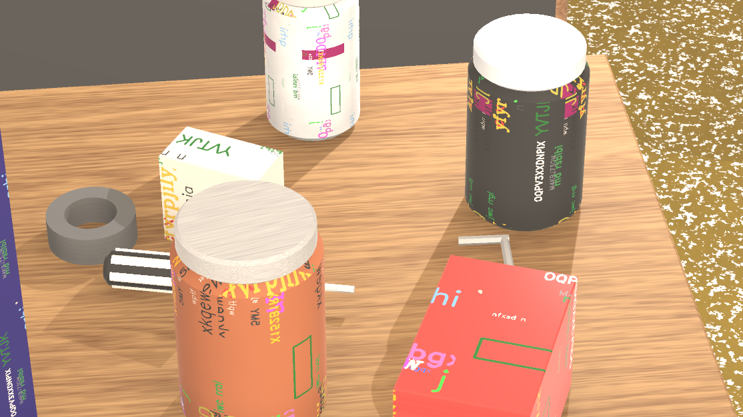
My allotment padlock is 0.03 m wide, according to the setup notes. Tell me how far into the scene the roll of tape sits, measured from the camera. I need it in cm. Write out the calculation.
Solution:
Physical size: about 5.3 cm
Opposite edges: (47, 230), (136, 221)
Size in pixels = sqrt((136 - 47)^2 + (230 - 221)^2) = 89 px
Focal length: about 2130 px
Distance from the camera = focal length * physical size / size in pixels = 2130 * 5.3 / 89 = 126.8 cm
